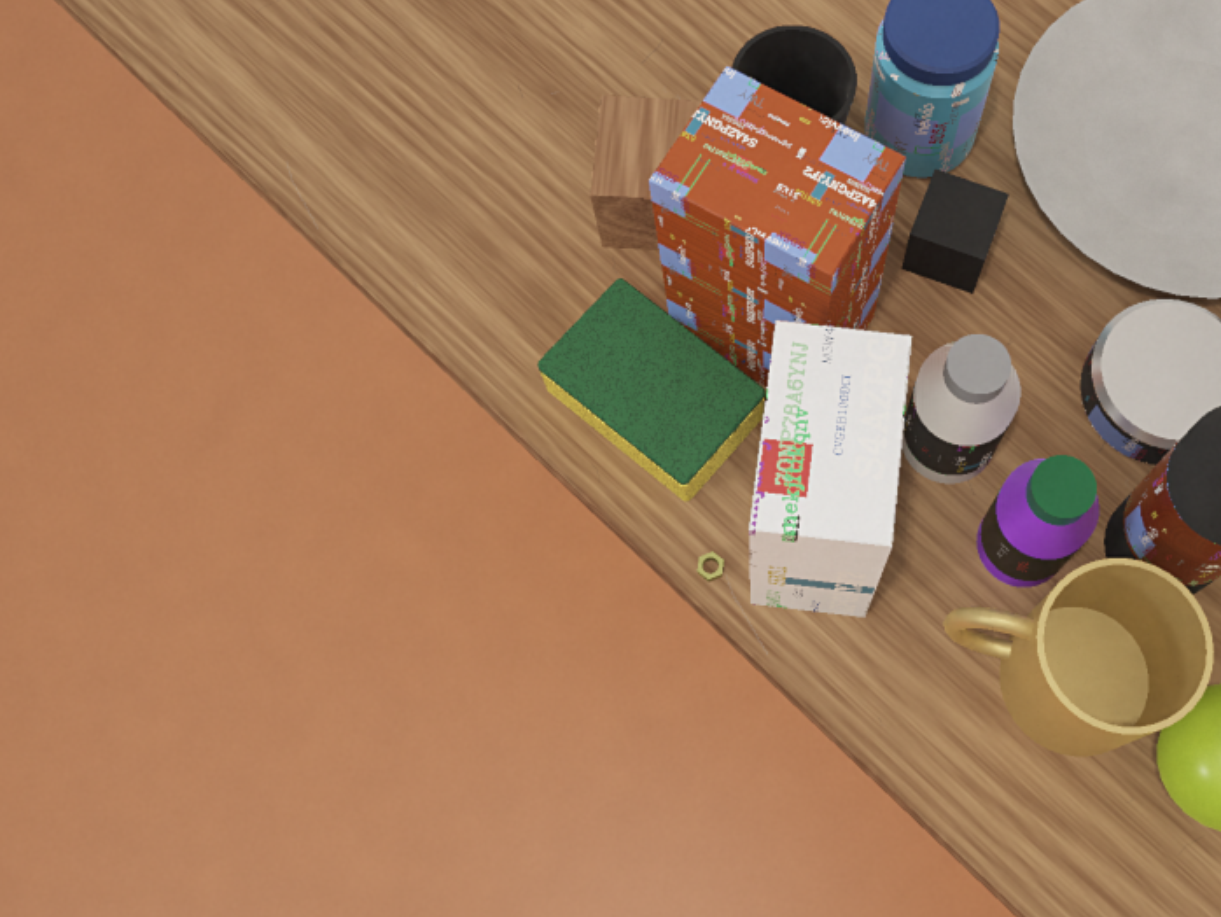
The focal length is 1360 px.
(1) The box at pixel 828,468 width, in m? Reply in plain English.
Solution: That'd be about 0.058 m.
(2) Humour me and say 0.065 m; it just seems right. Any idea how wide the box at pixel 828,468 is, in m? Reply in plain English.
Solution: Approximately 0.058 m.
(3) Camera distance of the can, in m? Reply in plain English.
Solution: Around 0.707 m.
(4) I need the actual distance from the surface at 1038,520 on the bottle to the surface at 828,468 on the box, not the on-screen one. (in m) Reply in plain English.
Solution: approx 0.117 m
